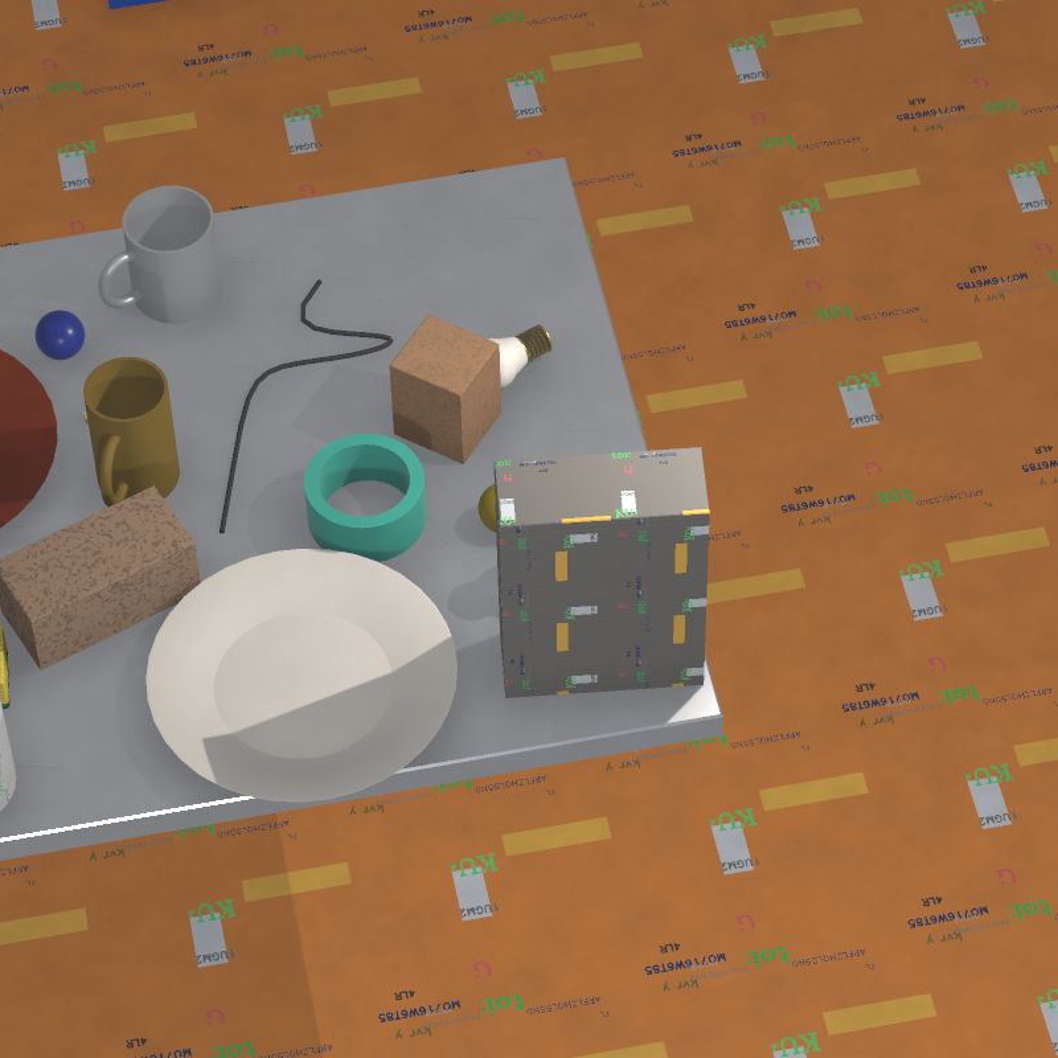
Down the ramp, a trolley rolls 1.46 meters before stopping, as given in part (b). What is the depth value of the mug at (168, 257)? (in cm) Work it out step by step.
Actual span ≈ 8.8 cm
Edge pixels: (124, 240), (219, 269)
Apparent span = sqrt((219 - 124)^2 + (269 - 240)^2) = 99 px
Focal length ≈ 3910 px
Depth = focal length * actual span / apparent span = 3910 * 8.8 / 99 = 347.6 cm
